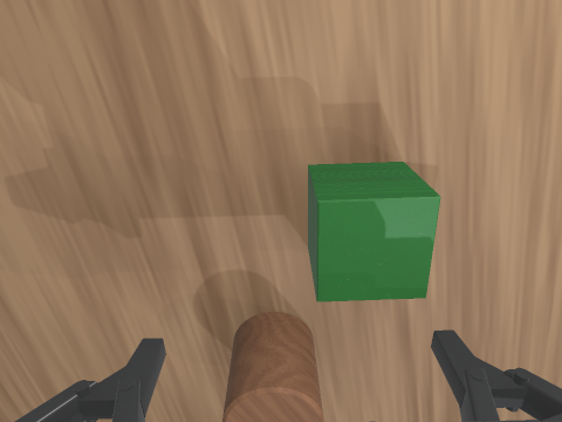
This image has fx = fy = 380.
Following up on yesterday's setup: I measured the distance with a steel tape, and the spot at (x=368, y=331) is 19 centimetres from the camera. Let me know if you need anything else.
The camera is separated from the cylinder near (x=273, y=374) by 14.9 centimetres.
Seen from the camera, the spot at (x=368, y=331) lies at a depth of 19 centimetres.
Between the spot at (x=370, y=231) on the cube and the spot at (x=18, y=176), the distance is 14 centimetres.
